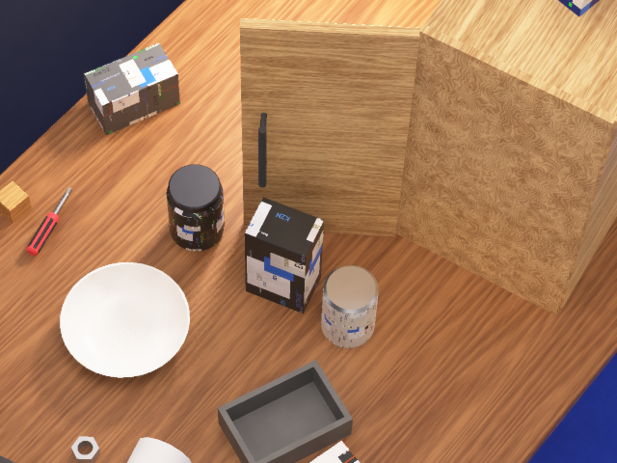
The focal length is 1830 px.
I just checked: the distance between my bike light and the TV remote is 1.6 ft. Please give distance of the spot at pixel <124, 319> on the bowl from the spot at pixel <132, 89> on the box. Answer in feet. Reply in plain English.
I'd say 1.1 ft.
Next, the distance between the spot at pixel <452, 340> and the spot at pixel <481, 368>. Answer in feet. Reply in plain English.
Close to 0.2 ft.
